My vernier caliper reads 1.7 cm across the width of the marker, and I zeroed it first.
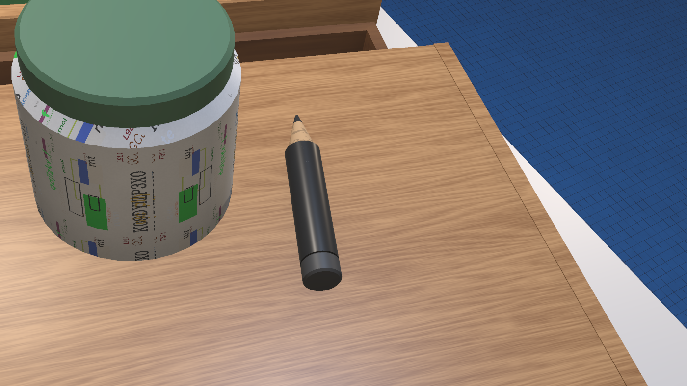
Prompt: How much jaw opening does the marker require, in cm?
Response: 1.7

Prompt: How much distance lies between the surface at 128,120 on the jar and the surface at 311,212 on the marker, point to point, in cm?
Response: 10.6

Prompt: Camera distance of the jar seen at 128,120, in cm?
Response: 30.3

